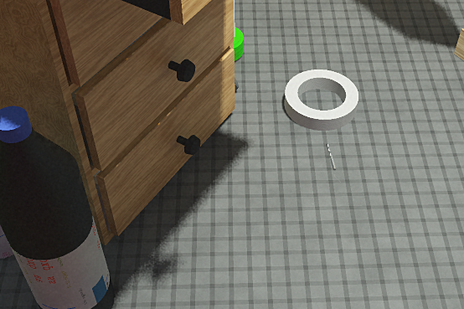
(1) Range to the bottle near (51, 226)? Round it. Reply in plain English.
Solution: The z-distance from the camera to the bottle near (51, 226) is 25 inches.
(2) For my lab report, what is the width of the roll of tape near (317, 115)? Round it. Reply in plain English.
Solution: The true width of the roll of tape near (317, 115) is 4 inches.
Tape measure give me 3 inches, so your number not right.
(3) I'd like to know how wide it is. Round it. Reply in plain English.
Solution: Measured across, the roll of tape near (317, 115) comes to 3 inches.
